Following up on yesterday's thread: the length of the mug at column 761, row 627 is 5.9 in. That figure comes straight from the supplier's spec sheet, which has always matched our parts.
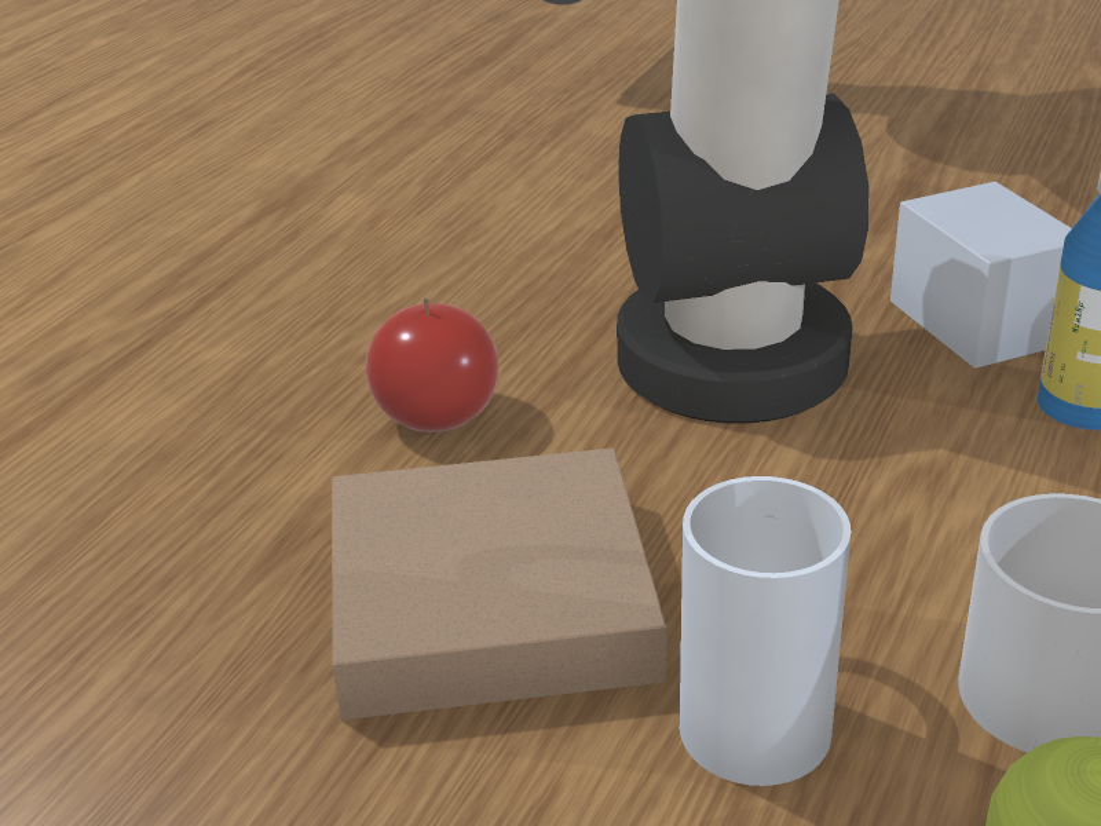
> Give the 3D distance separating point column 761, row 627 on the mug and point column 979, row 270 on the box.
17.1 in
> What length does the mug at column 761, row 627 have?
5.9 in
